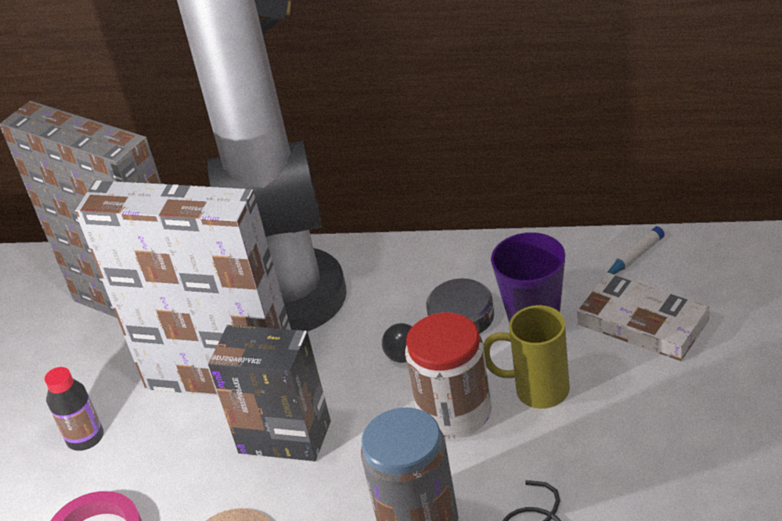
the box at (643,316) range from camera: 167 centimetres
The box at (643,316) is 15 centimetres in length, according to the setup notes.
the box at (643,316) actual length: 15 centimetres
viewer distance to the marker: 178 centimetres
